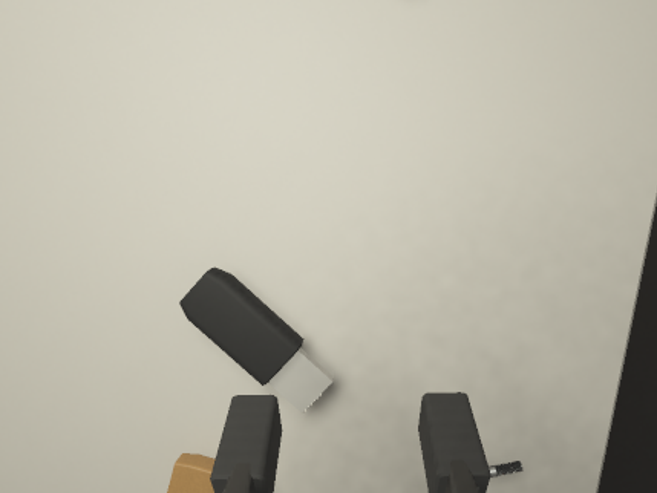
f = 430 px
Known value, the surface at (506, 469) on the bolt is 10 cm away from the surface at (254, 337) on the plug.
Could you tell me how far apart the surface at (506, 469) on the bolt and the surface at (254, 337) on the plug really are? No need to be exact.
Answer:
You said it's 10 cm.
